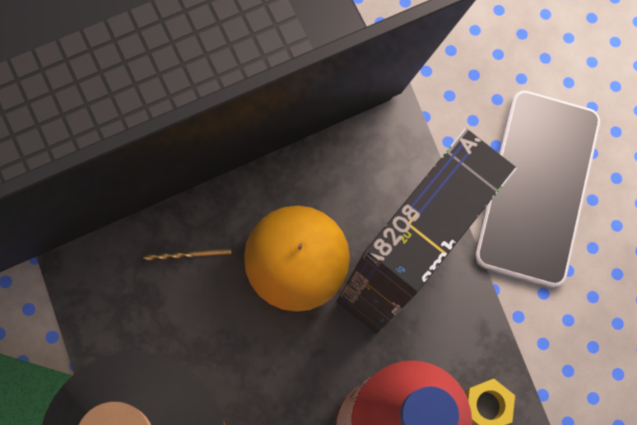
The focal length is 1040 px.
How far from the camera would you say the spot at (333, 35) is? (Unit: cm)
78.8 cm
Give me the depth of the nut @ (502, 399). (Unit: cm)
73.1 cm
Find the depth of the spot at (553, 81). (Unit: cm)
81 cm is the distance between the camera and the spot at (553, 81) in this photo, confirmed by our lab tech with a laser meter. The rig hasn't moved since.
81 cm
